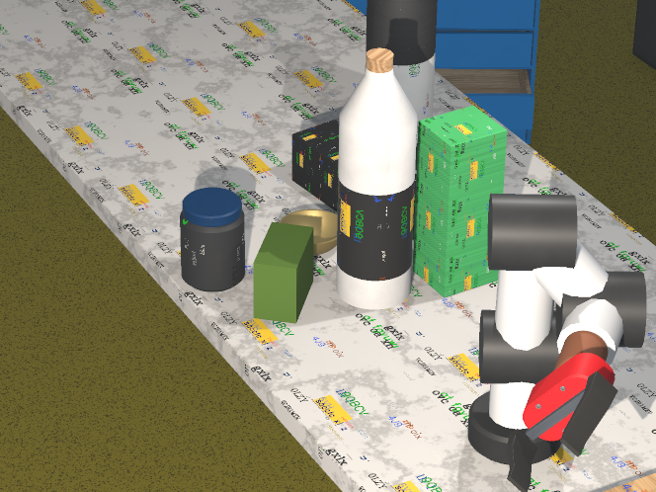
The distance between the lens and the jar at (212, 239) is 8.5 feet.
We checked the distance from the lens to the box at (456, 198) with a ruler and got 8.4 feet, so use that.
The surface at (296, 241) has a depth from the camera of 8.5 feet.
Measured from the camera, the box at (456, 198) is 8.4 feet away.
